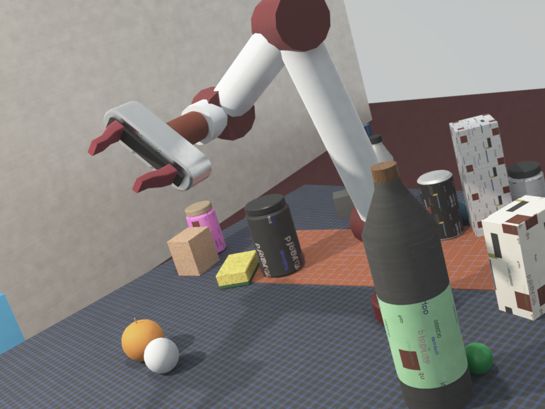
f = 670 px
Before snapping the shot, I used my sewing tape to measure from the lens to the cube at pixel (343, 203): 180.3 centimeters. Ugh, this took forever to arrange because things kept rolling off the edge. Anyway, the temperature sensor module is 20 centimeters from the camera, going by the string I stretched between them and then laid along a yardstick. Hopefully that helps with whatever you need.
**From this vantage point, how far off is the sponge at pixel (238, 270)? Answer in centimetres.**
157

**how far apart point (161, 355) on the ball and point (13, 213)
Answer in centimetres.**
315.2

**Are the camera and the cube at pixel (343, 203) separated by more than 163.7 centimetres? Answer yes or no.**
Yes.

